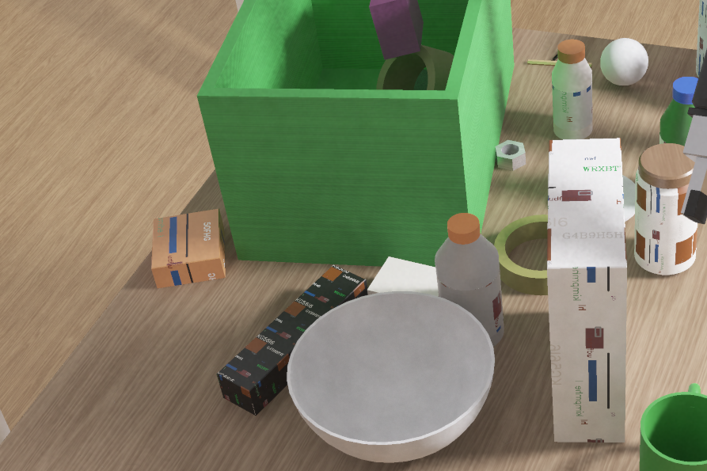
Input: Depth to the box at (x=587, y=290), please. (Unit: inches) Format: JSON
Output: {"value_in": 41.3}
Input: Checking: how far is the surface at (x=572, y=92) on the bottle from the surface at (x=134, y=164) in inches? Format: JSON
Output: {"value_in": 65.4}
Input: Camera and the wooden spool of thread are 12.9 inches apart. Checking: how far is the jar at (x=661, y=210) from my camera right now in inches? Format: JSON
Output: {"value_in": 49.6}
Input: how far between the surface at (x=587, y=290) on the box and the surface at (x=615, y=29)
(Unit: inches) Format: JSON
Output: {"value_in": 85.5}
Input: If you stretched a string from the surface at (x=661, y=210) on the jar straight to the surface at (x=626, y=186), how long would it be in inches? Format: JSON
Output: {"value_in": 6.7}
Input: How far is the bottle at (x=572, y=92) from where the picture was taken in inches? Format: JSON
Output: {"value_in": 57.6}
